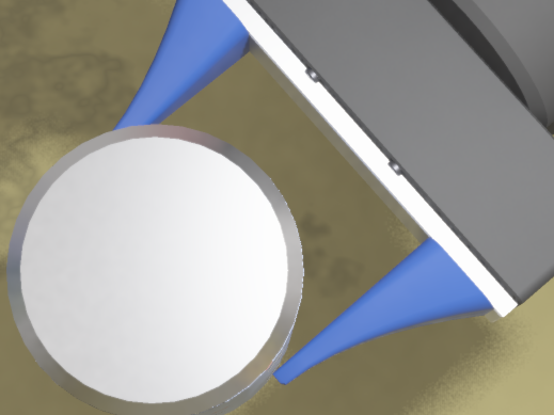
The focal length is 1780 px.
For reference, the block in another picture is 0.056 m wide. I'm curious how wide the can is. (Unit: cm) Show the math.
Depth ≈ 44.0 cm
Endpoints: (13, 233), (297, 311)
Size in pixels = √((297 - 13)² + (311 - 233)²) = 295 px
Real size = depth × size in pixels / focal length = 44.0 × 295 / 1780 = 7.3 cm
